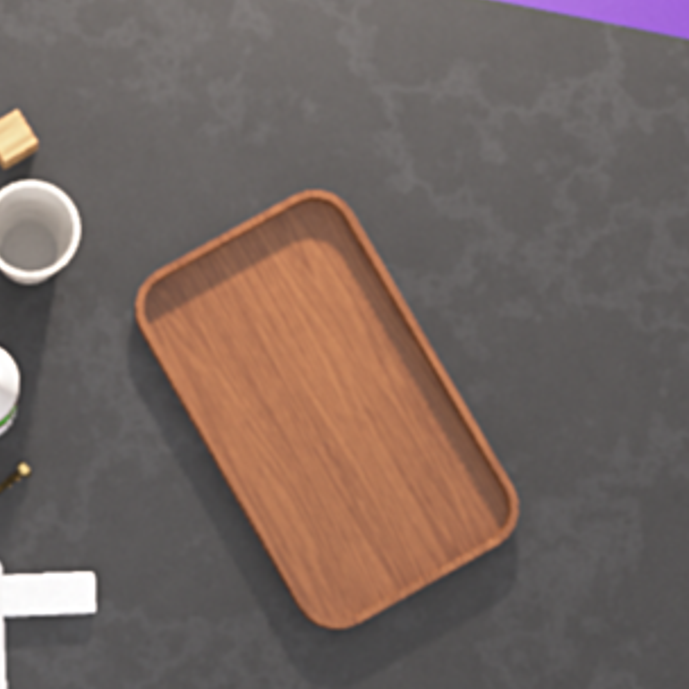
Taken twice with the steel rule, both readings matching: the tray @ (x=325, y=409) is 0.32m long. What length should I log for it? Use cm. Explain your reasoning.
Physical size ~ 32.0 cm (as stated)
There's nothing to calculate: the length is 32.0 cm.
